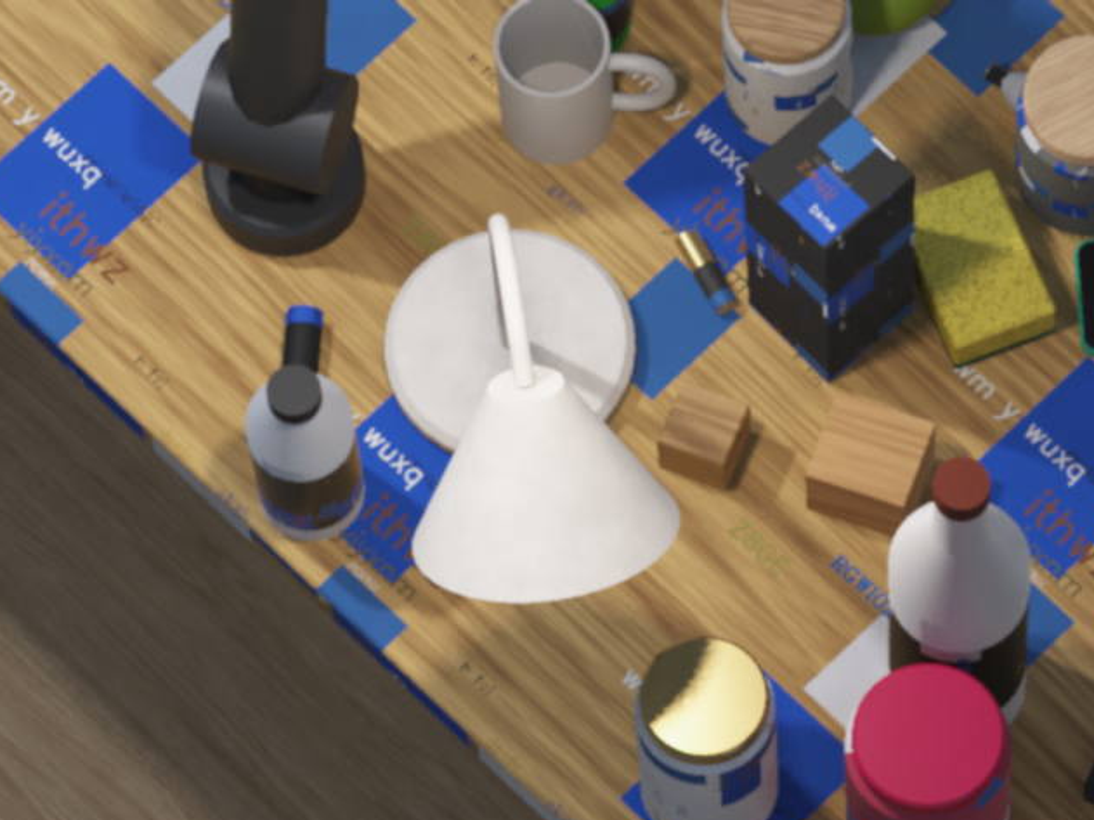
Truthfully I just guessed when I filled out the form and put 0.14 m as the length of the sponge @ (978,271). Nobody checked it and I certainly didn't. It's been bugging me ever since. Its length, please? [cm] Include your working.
Distance ≈ 451.3 cm
Endpoints: (938, 189), (1009, 349)
Apparent size = √((1009 - 938)² + (349 - 189)²) = 175 px
Focal length ≈ 8010 px
Actual size = distance · apparent size / focal length = 451.3 · 175 / 8010 = 9.9 cm
